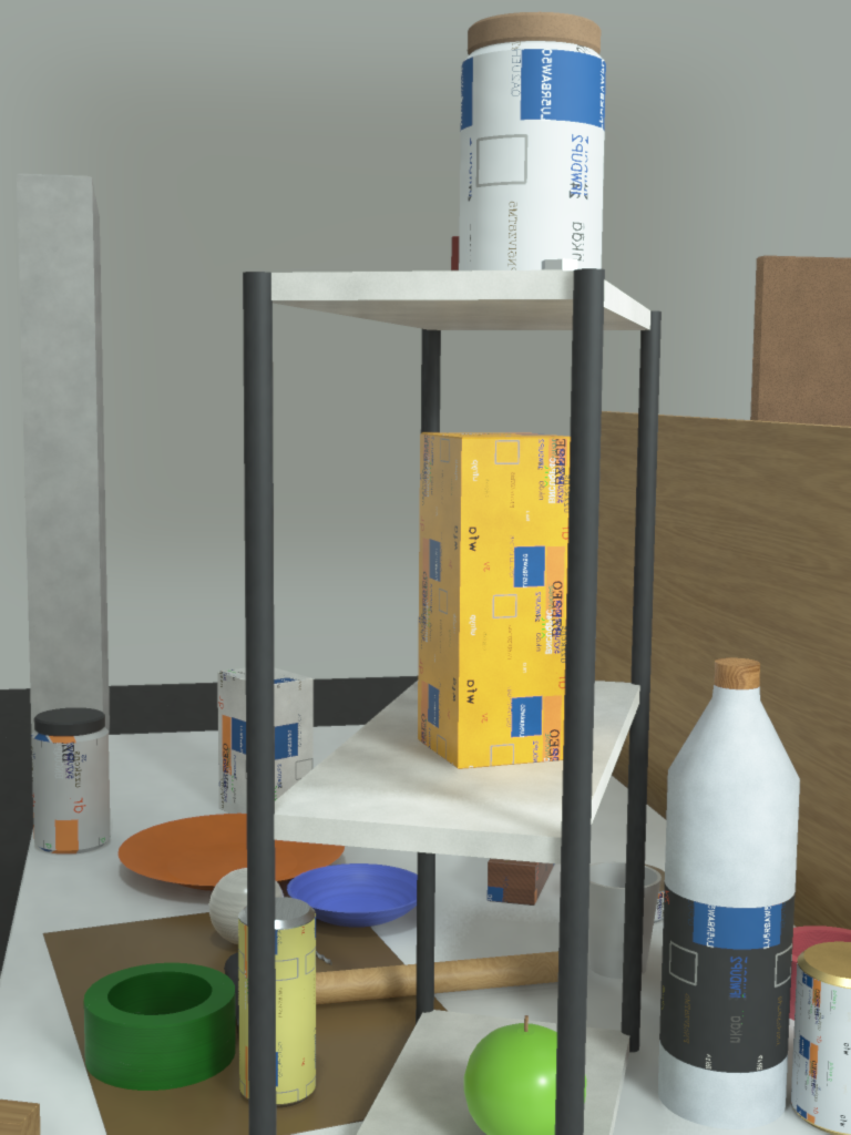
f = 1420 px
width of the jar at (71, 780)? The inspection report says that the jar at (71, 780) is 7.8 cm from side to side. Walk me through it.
True span ≈ 7.8 cm (your figure)
No estimate is needed, so the answer is 7.8 cm.
